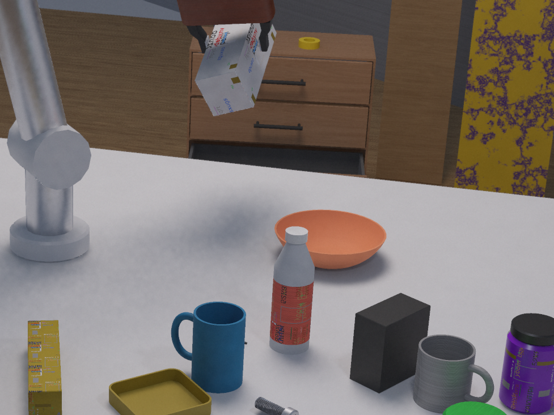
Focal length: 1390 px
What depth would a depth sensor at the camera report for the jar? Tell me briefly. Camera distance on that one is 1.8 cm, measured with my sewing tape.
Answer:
I think there's been a mix-up: it looks like 1.75 m, not 1.8 cm.
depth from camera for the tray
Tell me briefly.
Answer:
It's about 1.77 m away.
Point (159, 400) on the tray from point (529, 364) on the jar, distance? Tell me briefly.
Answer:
approx 0.47 m
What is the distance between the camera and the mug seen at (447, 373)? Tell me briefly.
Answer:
Depth: 1.75 m.
